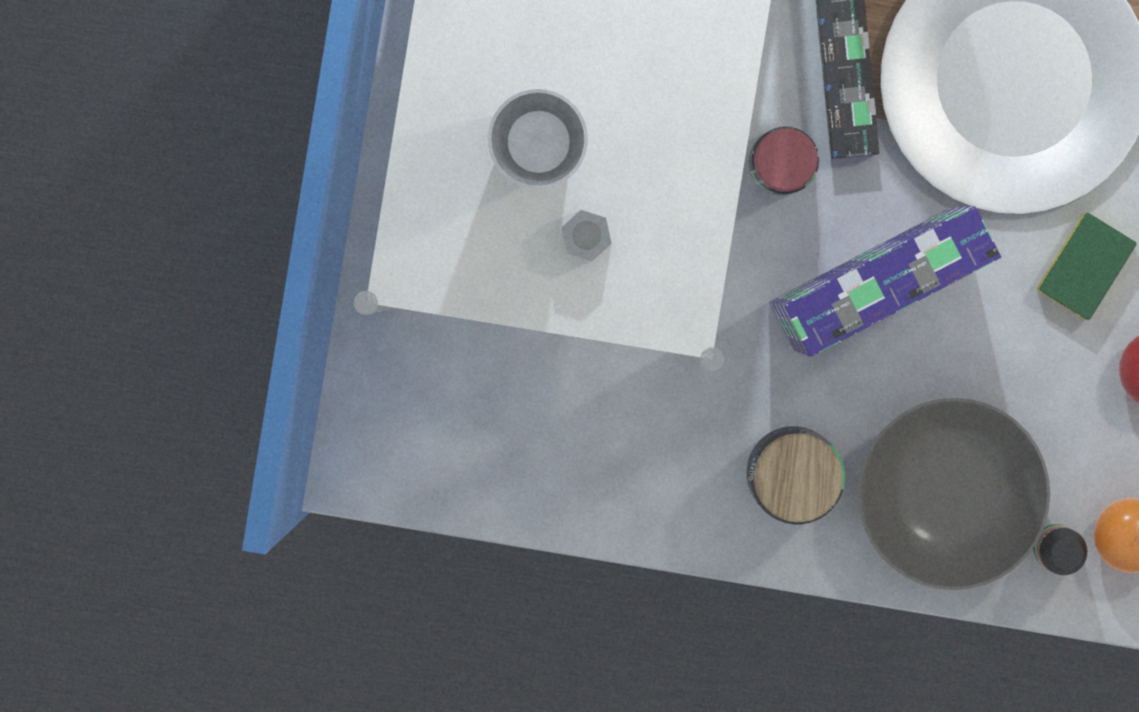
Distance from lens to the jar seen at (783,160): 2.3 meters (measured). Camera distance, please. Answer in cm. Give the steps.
Distance from the camera ≈ 230.0 cm (as stated)
So the depth is 230.0 cm.
